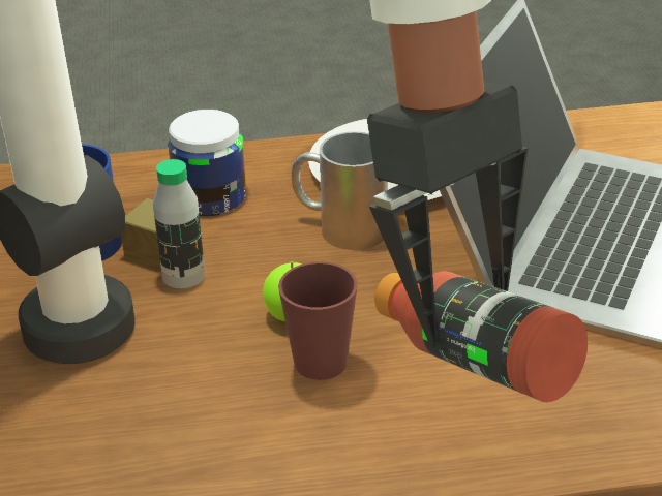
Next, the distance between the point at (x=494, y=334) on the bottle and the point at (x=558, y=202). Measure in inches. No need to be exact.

around 28 in

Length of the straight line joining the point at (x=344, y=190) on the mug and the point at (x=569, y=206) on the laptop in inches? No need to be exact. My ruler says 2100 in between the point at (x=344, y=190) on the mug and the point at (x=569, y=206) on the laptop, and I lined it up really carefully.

2100 in can't be right. It looks like about 11 in.

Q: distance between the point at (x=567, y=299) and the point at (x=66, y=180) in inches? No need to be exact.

around 20 in

